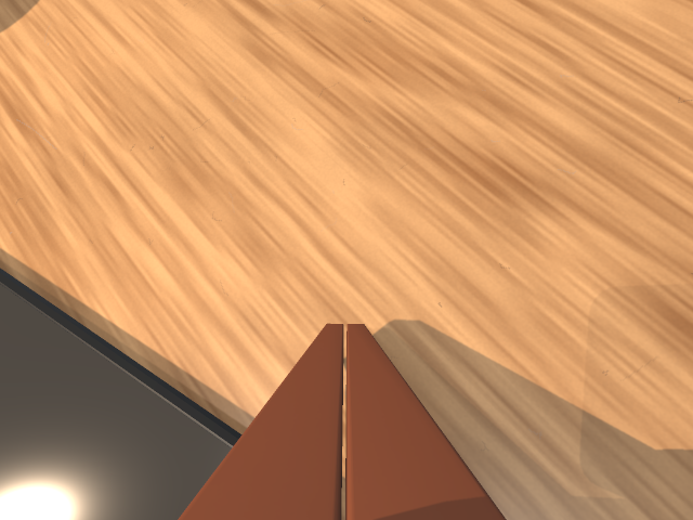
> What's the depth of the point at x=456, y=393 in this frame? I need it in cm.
around 11 centimeters
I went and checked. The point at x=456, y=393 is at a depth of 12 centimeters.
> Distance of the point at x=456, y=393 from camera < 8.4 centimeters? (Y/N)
N
